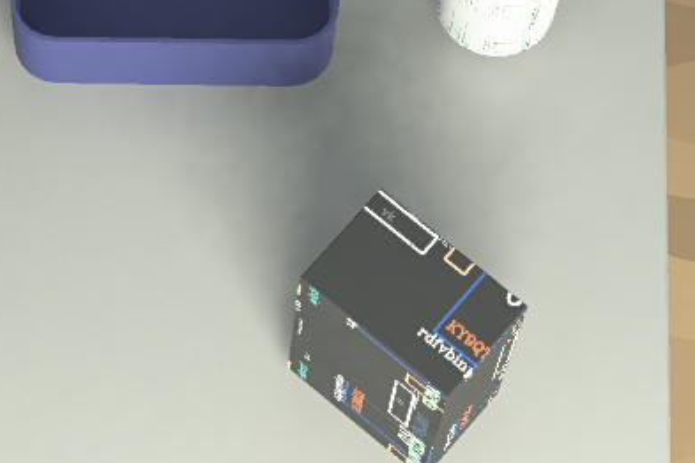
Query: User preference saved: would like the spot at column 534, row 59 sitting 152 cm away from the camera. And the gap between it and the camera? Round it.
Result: about 194 cm
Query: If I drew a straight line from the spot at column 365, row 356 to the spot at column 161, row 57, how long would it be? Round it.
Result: about 25 cm
